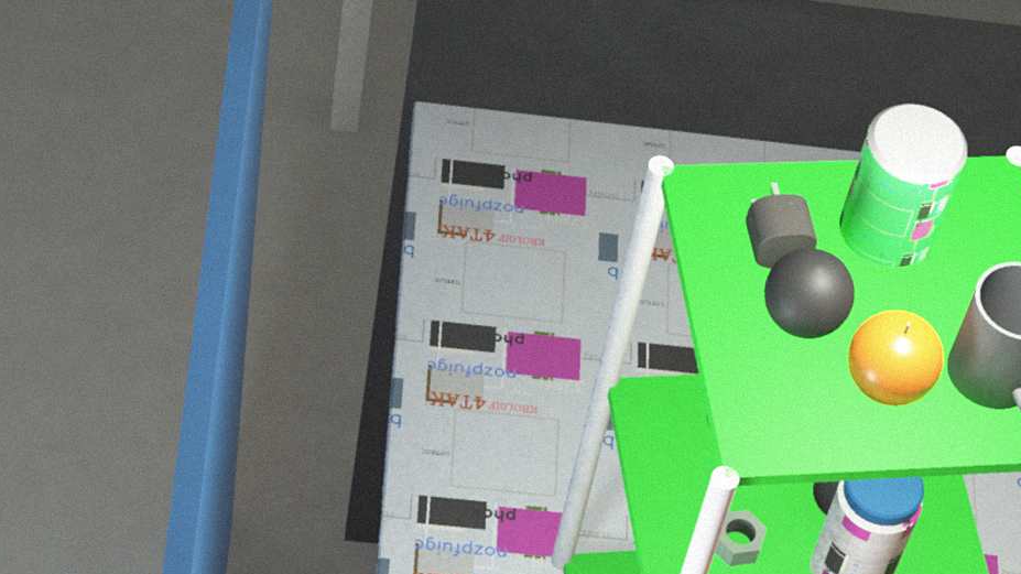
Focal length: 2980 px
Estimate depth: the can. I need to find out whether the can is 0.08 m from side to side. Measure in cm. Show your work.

Physical size ≈ 7.2 cm
Edge pixels: (854, 170), (948, 202)
Apparent size = √((948 − 854)² + (202 − 170)²) = 99 px
Depth = focal length × physical size ÷ apparent size = 2980 × 7.2 ÷ 99 = 216.7 cm
